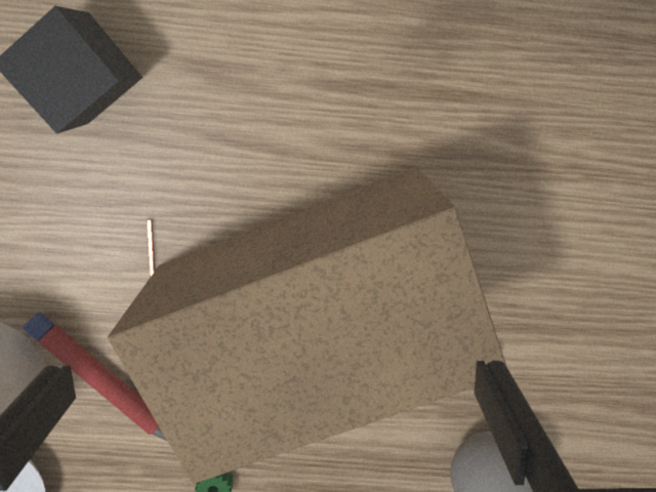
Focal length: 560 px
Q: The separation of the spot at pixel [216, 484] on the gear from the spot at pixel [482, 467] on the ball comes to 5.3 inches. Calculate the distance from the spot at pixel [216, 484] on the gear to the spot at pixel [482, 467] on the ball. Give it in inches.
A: 5.3 inches
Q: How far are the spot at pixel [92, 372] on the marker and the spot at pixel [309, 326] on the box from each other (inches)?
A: roughly 5.2 inches
